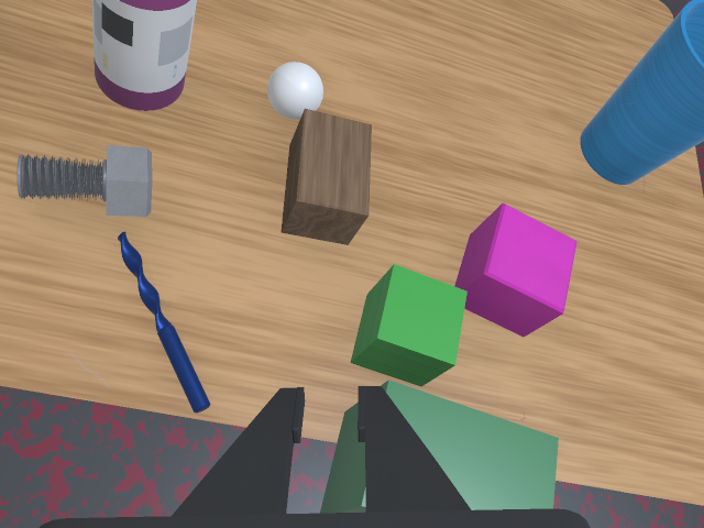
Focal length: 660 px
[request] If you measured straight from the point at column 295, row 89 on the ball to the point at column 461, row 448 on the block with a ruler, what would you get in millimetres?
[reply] approx 201 mm
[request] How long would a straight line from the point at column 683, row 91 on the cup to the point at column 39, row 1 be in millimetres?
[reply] I get 349 mm.
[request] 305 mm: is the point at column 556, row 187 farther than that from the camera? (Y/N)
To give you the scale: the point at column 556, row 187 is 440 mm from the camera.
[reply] Y
